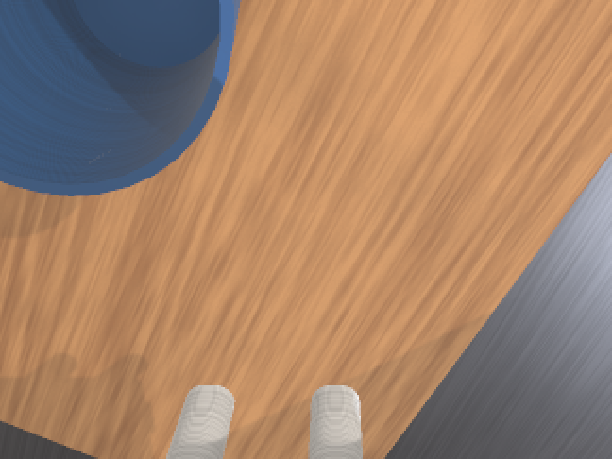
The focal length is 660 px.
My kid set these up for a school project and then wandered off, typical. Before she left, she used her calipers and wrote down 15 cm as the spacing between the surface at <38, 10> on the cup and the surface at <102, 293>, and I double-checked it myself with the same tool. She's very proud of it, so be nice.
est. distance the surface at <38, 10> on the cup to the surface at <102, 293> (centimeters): 15
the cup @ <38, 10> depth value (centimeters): 28
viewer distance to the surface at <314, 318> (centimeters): 37
